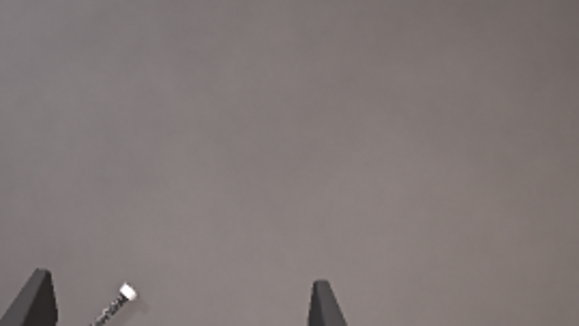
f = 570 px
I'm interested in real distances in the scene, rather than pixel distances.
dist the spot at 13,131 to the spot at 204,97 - 8.4 centimetres.
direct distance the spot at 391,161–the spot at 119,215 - 11.1 centimetres.
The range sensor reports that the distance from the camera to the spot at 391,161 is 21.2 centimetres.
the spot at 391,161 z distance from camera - 21.2 centimetres.
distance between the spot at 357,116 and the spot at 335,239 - 4.8 centimetres.
